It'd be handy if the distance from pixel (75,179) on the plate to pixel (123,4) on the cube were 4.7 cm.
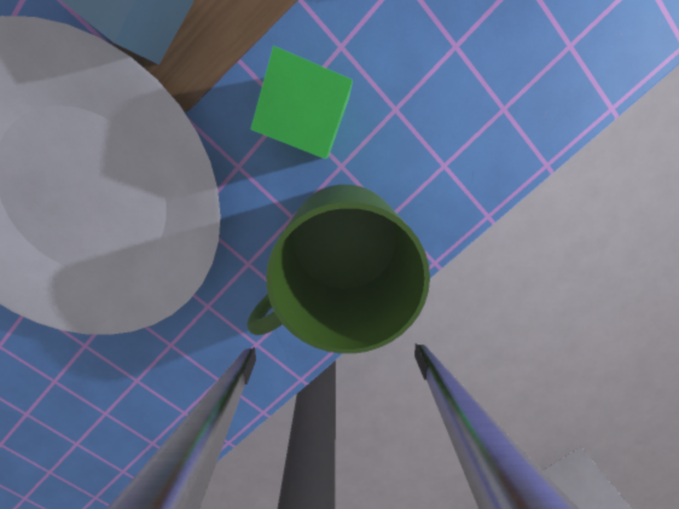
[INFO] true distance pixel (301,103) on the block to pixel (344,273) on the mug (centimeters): 13.4
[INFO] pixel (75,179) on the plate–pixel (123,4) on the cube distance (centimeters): 13
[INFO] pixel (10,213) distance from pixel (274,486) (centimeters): 140.5
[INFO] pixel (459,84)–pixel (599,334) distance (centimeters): 120.9
